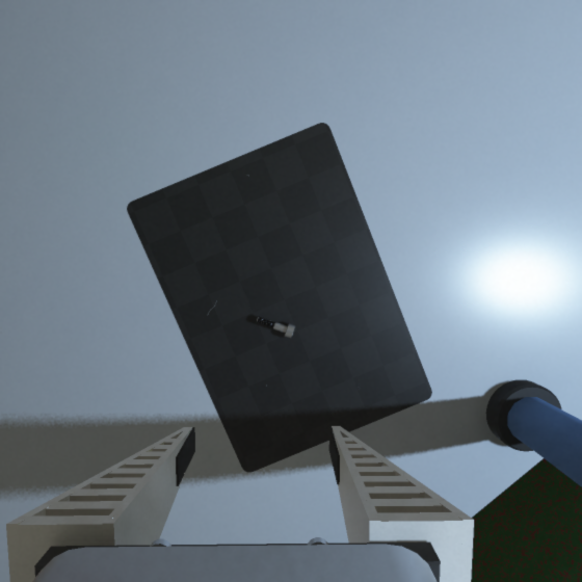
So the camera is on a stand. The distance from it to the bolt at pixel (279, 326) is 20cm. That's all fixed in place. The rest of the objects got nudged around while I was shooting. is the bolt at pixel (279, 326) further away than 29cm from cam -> No.
